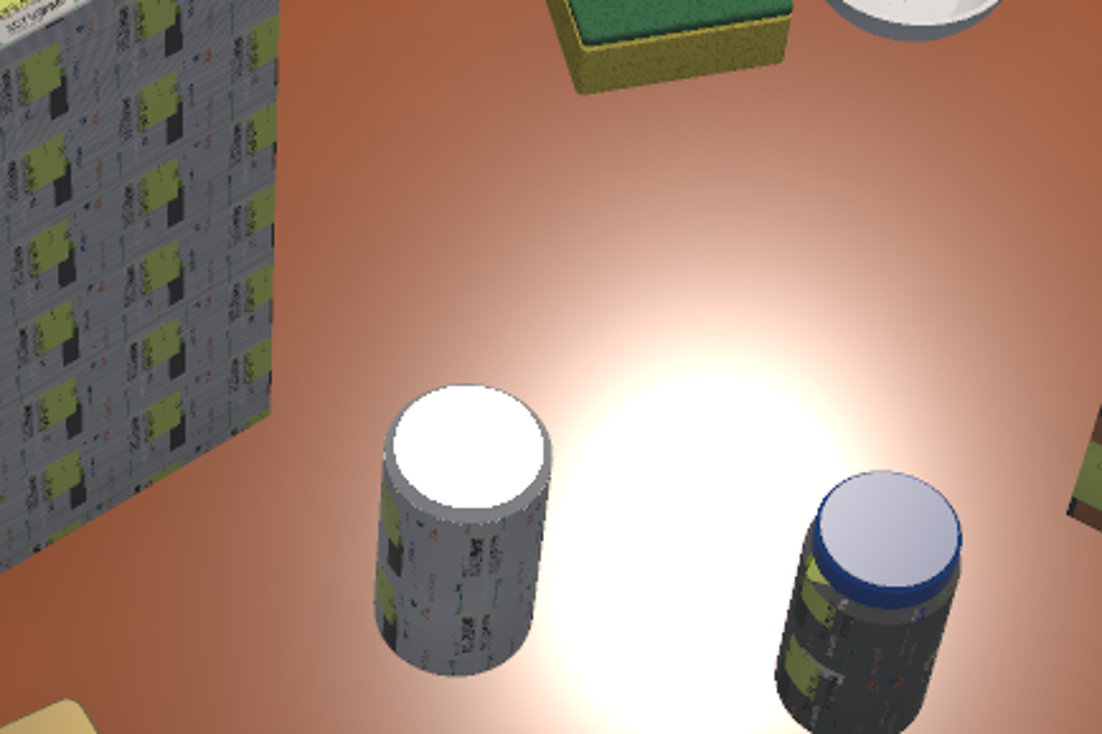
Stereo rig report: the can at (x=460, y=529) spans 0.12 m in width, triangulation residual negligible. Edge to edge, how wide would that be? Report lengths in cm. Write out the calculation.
Actual size ≈ 12.0 cm (your figure)
So the width is 12.0 cm.
